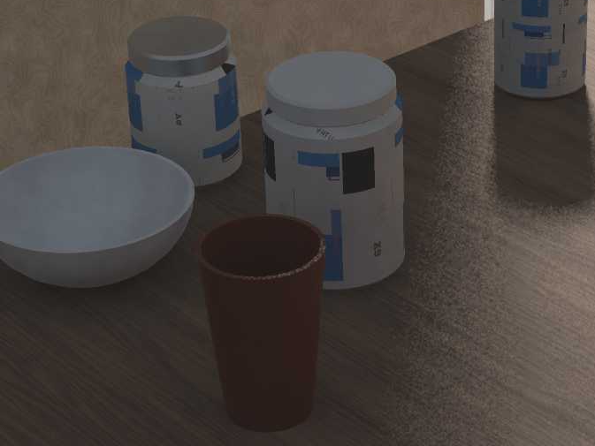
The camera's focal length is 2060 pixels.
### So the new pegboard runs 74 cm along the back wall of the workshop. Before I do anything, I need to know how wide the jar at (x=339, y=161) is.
around 8.2 cm

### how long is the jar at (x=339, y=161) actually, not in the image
around 14.5 cm

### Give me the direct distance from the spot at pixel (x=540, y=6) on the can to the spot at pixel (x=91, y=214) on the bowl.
around 34.7 cm

